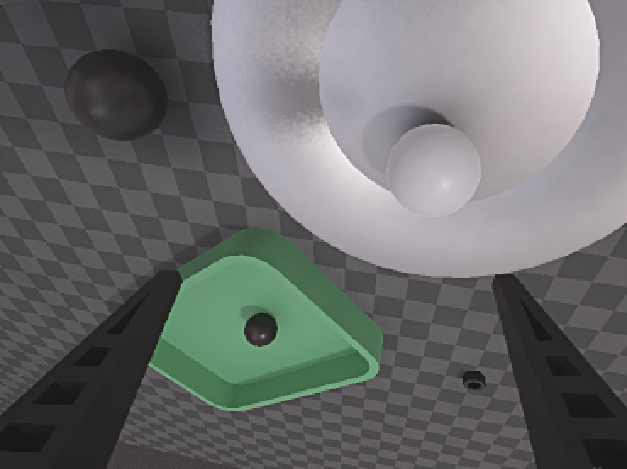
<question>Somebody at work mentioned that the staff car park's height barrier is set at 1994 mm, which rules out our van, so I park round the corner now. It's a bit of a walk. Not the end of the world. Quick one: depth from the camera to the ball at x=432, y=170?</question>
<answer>152 mm.</answer>
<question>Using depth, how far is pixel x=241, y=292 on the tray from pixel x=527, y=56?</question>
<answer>247 mm.</answer>
